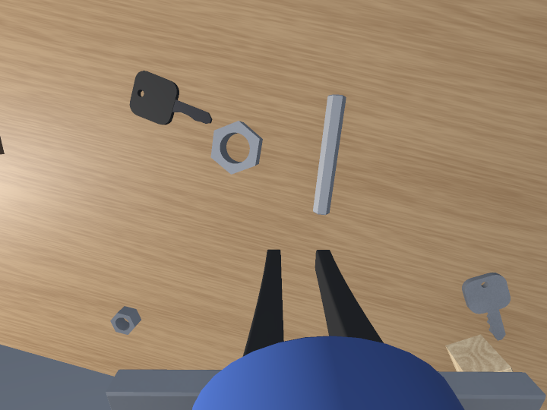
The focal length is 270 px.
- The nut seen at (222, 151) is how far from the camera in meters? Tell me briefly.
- I'd say 0.153 m.
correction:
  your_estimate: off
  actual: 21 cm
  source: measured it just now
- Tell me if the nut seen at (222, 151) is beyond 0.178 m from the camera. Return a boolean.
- True
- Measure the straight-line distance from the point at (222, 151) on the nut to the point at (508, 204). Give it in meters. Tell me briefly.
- Straight line: 0.228 m.
